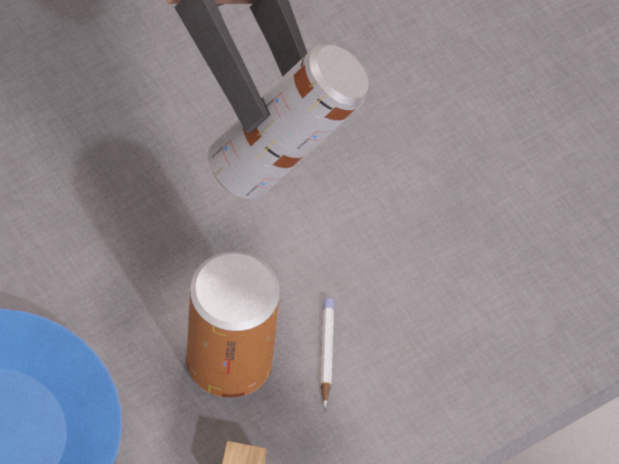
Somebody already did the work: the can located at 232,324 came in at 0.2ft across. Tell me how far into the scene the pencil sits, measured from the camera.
8.4ft
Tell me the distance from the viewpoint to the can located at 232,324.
8ft
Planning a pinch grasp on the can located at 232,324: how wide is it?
0.2ft
